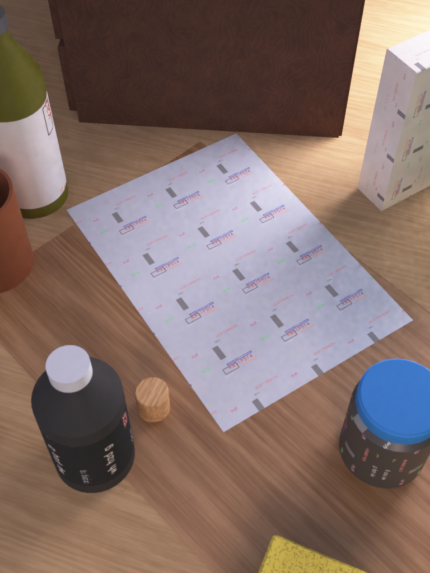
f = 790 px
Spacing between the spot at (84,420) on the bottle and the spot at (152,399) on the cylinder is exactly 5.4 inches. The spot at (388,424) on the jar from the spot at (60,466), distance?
12.3 inches
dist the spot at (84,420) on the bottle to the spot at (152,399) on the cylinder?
From what you told me, 5.4 inches.
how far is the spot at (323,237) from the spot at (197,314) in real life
It comes to 7.6 inches.
